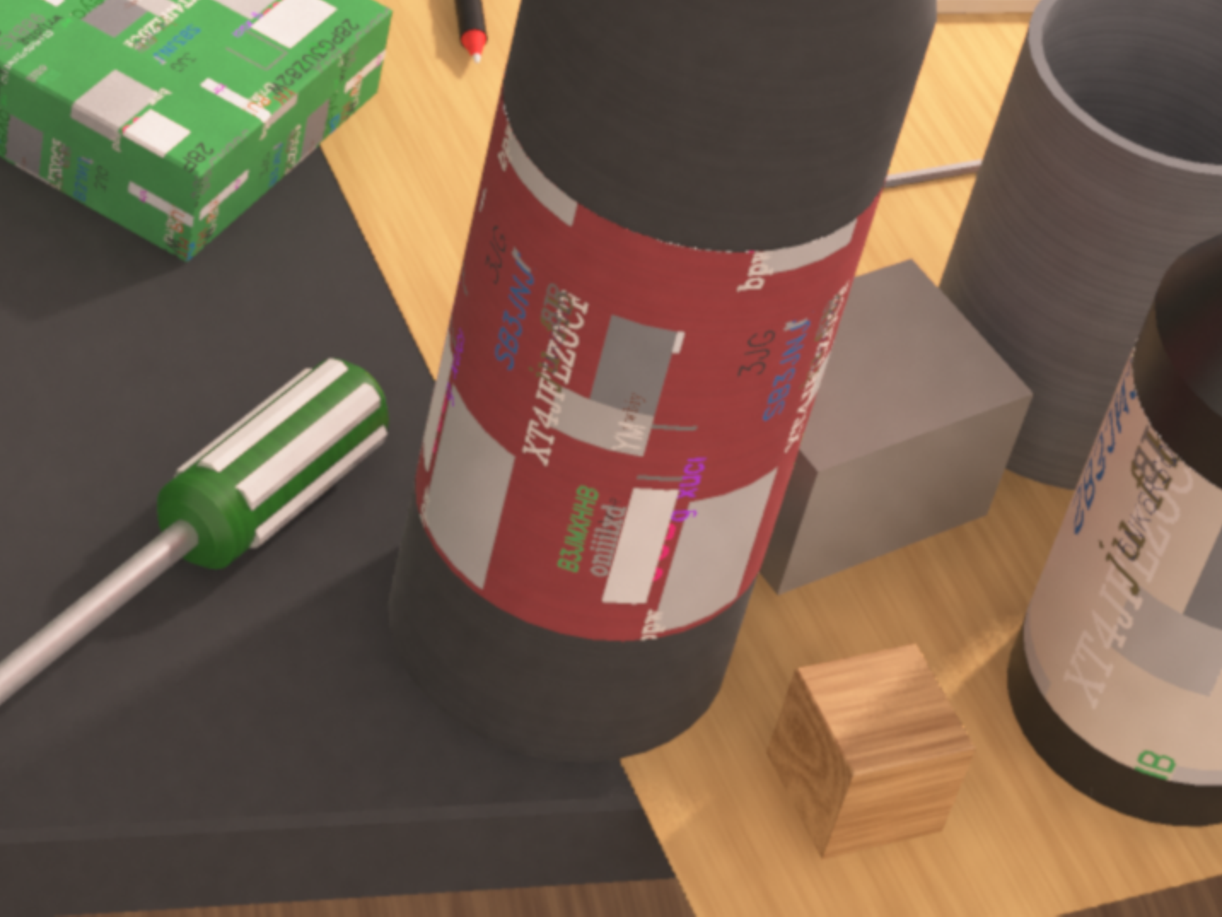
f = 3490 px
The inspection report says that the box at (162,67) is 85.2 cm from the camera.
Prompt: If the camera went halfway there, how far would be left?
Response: 42.6 cm

